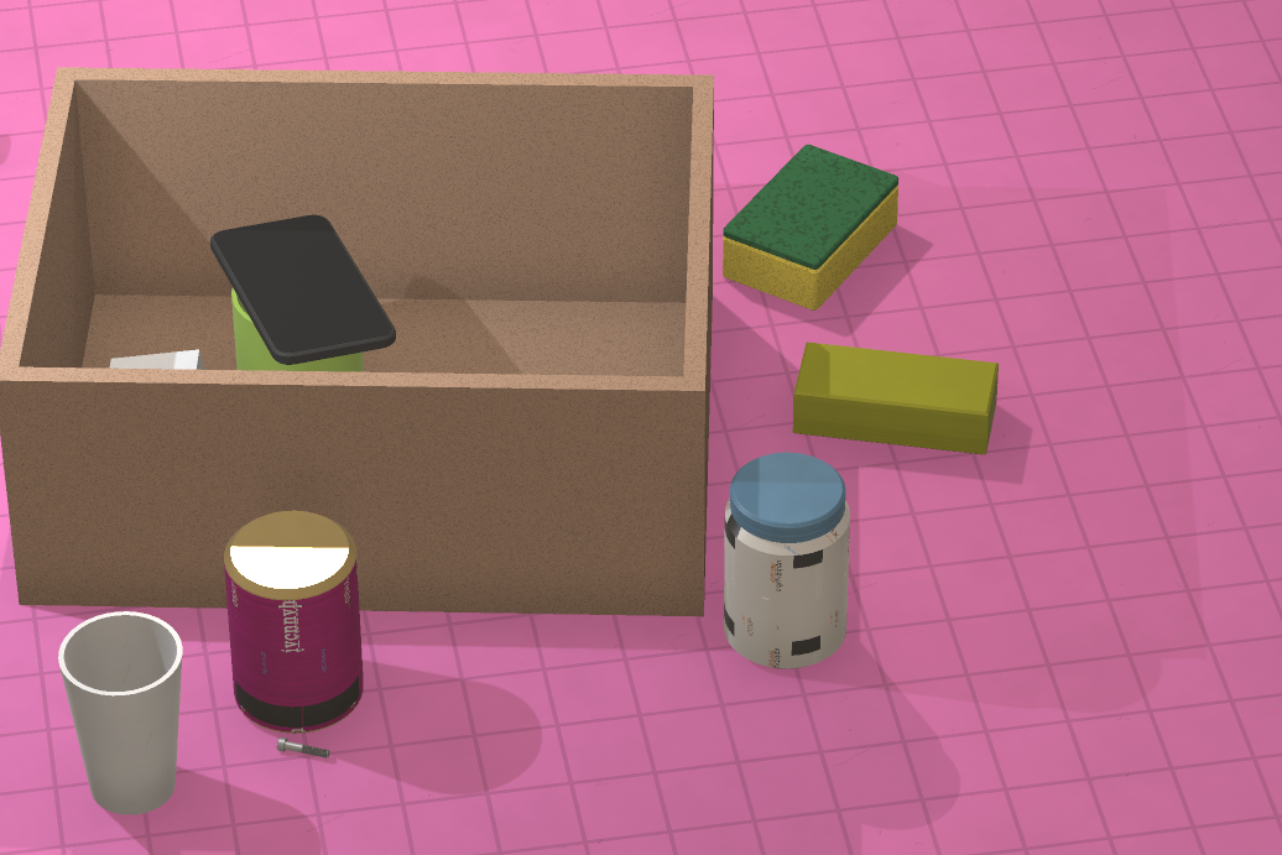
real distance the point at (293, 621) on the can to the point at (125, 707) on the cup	0.4 feet.
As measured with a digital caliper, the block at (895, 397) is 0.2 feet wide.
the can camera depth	9.8 feet.
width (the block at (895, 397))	0.2 feet.
